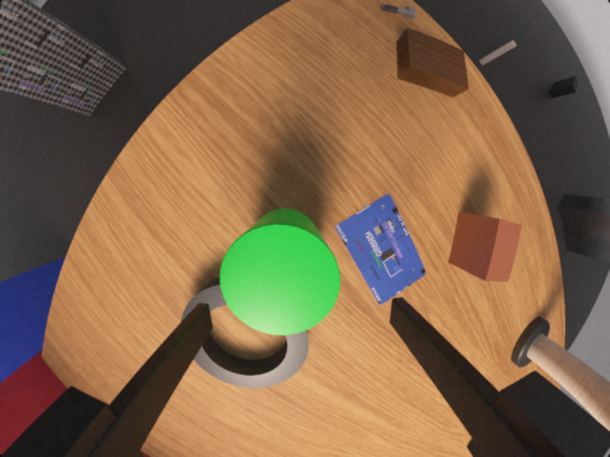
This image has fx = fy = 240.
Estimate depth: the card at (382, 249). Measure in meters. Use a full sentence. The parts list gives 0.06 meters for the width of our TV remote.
The camera sees the card at (382, 249) at a depth of 0.192 meters.
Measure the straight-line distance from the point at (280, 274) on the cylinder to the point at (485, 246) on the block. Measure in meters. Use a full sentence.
The direct distance between the point at (280, 274) on the cylinder and the point at (485, 246) on the block works out to 0.164 meters.
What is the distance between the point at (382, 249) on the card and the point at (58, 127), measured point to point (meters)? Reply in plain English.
Straight-line distance, the point at (382, 249) on the card to the point at (58, 127): 2.175 meters.
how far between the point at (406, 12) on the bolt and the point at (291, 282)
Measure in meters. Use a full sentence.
A straight line from the point at (406, 12) on the bolt to the point at (291, 282) would be 0.265 meters long.
